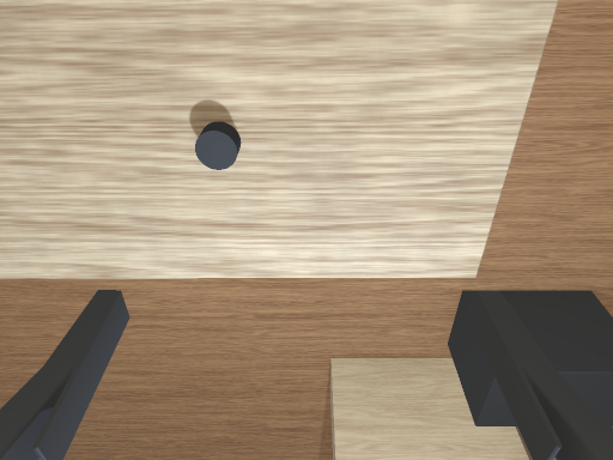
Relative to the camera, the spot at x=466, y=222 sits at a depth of 48 centimetres.
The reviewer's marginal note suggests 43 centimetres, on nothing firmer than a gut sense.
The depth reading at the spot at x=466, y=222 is 48 centimetres.
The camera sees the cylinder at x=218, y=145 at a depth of 40 centimetres.
